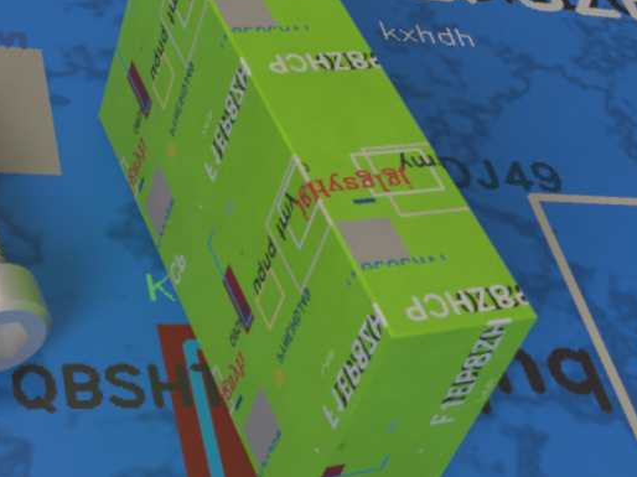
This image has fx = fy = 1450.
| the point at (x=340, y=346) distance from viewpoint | 36 cm. |
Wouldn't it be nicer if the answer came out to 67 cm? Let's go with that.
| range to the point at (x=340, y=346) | 36 cm. |
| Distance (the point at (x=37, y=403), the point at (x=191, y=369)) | 5 cm. |
